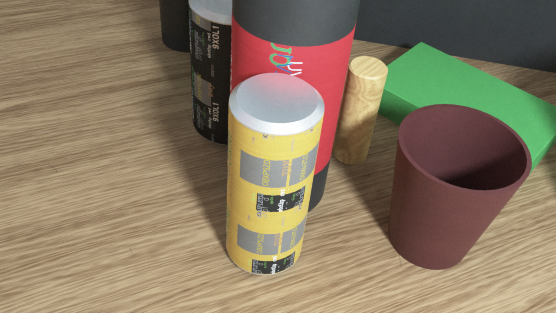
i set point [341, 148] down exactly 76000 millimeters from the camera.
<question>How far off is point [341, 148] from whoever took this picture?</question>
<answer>I think there's been a mix-up: it looks like 466 millimeters, not 76000 millimeters.</answer>
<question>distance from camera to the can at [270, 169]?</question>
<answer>About 316 millimeters from the camera.</answer>
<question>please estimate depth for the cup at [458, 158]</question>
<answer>Somewhere near 410 millimeters.</answer>
